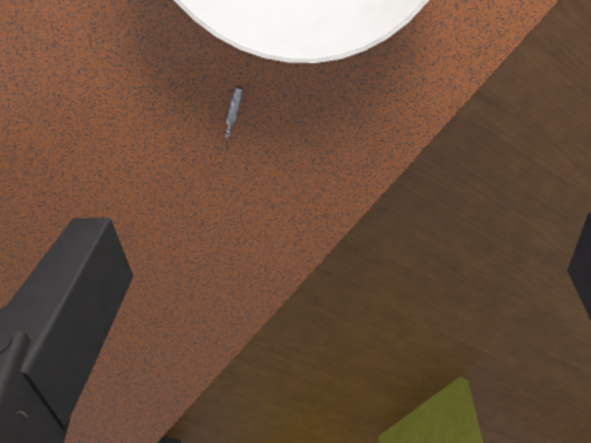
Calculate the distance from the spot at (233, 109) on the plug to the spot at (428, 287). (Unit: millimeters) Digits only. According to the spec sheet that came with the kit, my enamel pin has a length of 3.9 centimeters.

1427

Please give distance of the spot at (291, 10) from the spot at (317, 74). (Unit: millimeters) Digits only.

62

